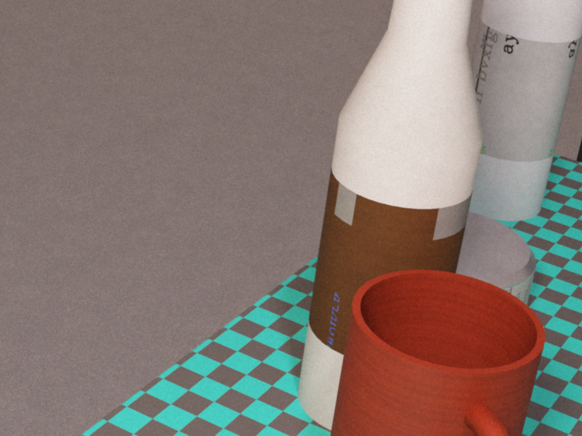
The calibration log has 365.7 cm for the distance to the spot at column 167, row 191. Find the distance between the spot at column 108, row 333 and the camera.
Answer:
Approximately 295.9 cm.
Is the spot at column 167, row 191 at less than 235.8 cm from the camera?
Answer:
Nope.
